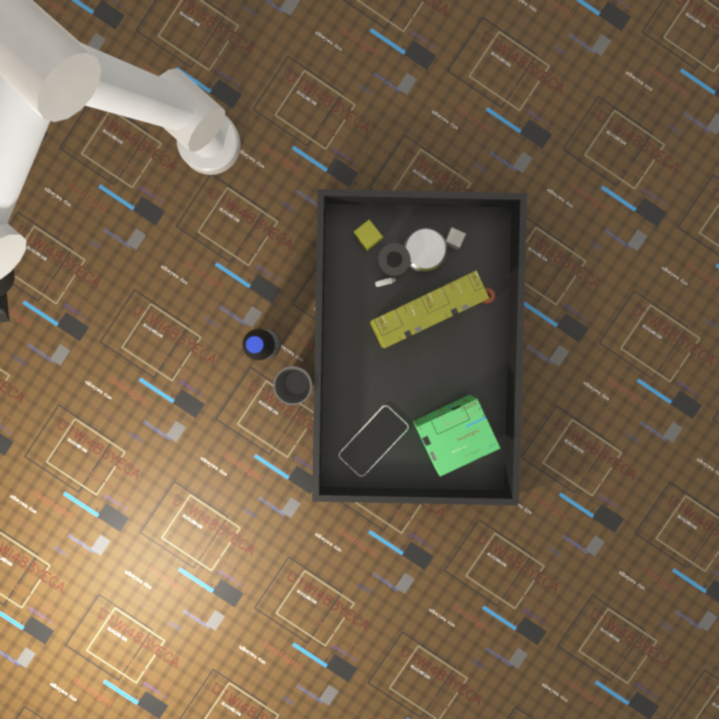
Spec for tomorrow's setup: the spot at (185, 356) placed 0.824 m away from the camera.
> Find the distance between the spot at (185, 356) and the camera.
In camera coordinates, the spot at (185, 356) has a depth of 1.309 m.
